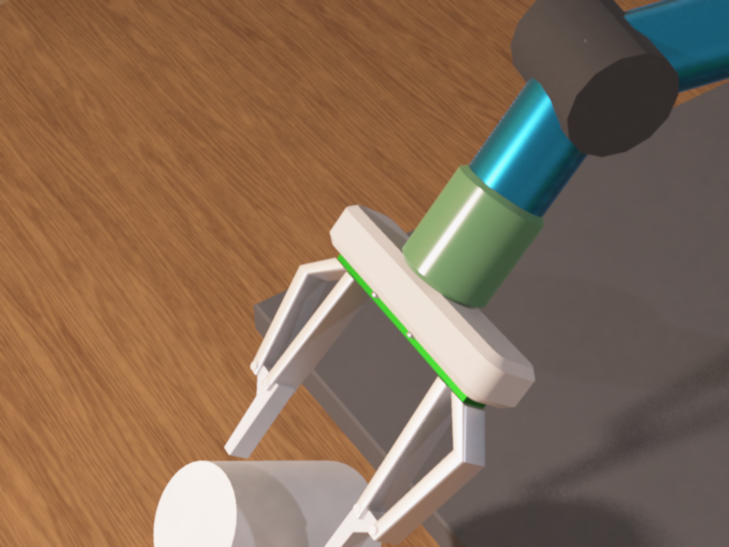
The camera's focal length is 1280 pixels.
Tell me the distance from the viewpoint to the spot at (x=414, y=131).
About 254.7 cm.

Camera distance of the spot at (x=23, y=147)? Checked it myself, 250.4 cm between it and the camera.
250.4 cm.

